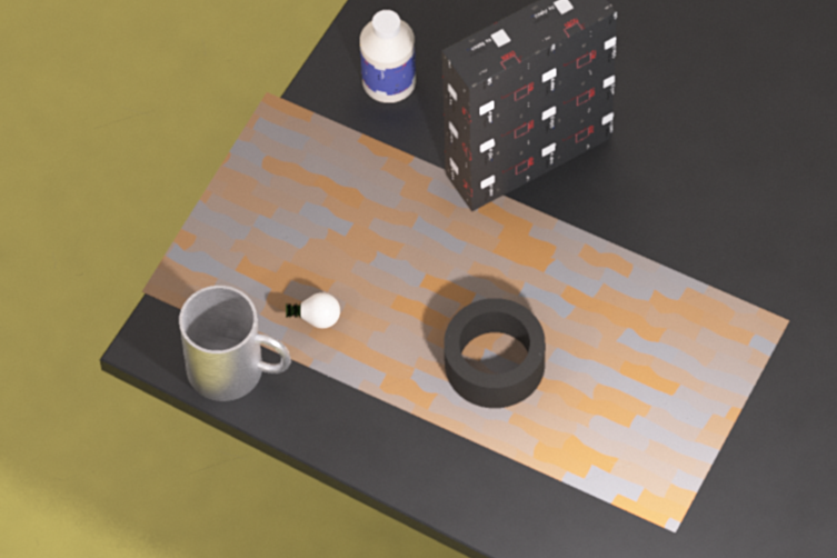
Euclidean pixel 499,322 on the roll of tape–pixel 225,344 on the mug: 0.3 metres.
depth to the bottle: 4.7 metres.
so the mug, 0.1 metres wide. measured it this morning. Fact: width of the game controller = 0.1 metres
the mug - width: 0.1 metres.
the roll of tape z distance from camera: 5 metres.
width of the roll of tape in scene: 0.1 metres.
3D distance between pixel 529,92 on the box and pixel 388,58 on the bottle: 0.2 metres.
